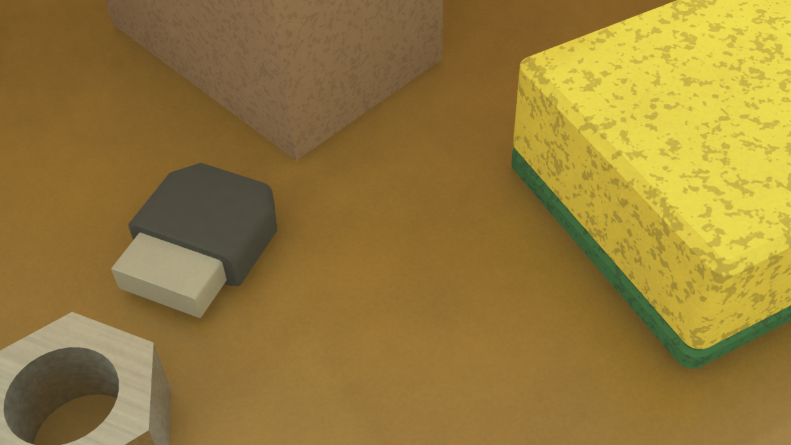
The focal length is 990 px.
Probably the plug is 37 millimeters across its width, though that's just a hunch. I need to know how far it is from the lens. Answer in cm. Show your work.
Actual span ≈ 2.8 cm
Opposite edges: (136, 214), (256, 260)
Span in pixels = √((256 − 136)² + (260 − 214)²) = 129 px
Distance = focal length × actual span ÷ span in pixels = 990 × 2.8 ÷ 129 = 21.5 cm
